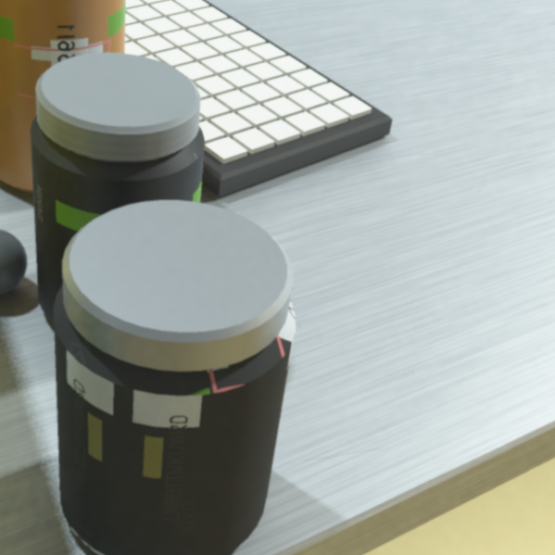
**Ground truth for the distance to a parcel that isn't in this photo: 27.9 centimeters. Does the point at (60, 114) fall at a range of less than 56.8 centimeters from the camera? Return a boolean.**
True

